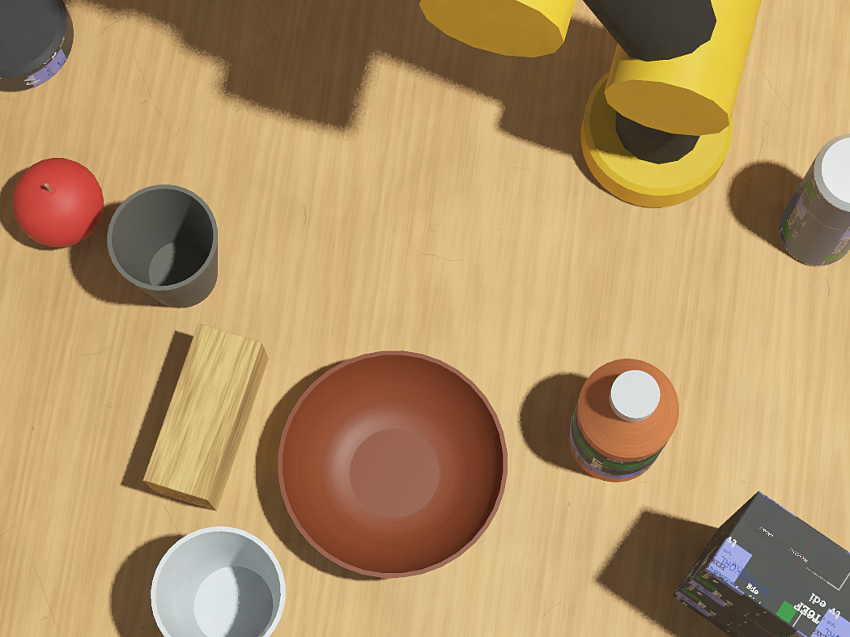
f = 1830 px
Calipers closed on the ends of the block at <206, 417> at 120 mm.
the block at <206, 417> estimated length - 120 mm
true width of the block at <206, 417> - 55 mm
